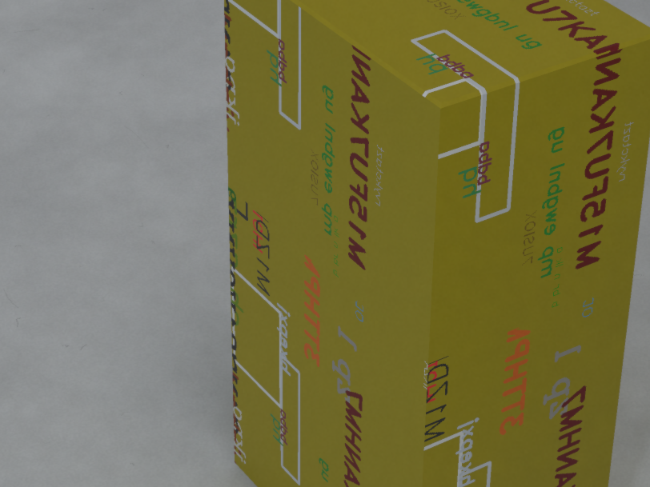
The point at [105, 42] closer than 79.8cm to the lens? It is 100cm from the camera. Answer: No.
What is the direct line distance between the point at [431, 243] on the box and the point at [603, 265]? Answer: 7.3cm.
